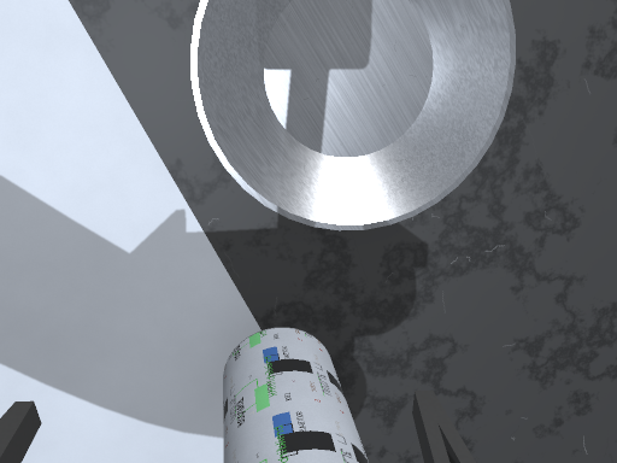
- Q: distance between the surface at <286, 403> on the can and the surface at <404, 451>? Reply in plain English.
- Roughly 0.154 metres.
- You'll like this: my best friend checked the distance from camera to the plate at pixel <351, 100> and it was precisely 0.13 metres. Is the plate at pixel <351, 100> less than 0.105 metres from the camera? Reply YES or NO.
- NO
